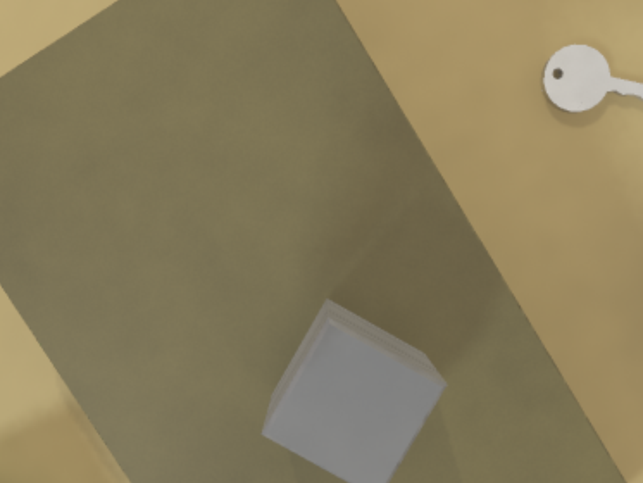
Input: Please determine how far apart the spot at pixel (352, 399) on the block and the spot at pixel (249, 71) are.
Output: ~9.3 cm.
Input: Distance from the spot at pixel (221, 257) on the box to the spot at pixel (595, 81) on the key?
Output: ~15.3 cm.
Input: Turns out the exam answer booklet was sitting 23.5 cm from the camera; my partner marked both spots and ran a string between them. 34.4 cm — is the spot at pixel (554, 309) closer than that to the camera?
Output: Yes.
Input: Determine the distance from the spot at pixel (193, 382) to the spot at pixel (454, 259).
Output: ~8.3 cm.
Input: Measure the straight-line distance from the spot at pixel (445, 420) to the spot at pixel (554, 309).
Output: ~8.1 cm.
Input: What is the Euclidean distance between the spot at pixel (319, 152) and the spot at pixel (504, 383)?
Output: ~8.5 cm.
